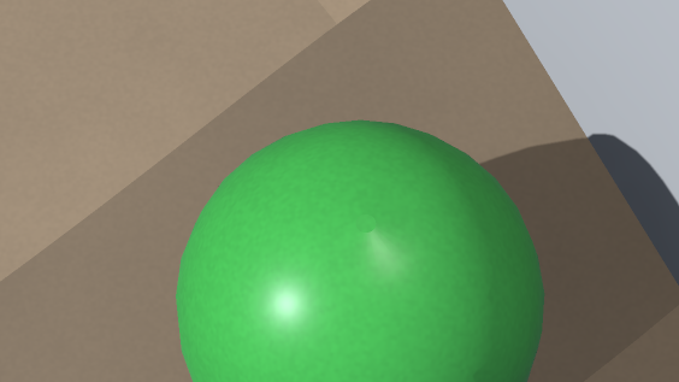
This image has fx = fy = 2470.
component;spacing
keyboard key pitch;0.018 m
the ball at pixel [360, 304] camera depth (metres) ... 0.267
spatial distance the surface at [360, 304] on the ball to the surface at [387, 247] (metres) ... 0.007
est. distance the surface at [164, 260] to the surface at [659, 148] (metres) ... 0.064
